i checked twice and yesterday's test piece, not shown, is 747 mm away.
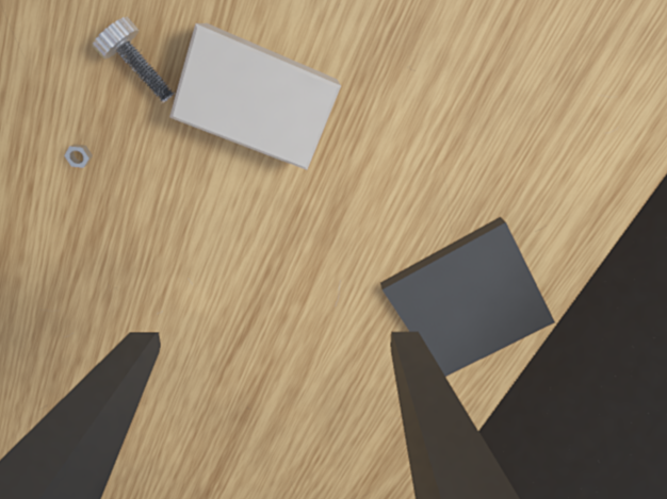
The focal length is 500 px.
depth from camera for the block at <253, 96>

203 mm

